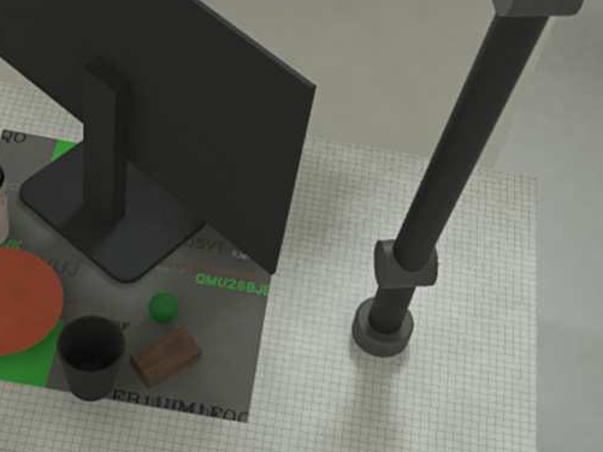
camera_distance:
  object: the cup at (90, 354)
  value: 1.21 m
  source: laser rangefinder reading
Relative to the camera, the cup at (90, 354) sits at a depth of 1.21 m.
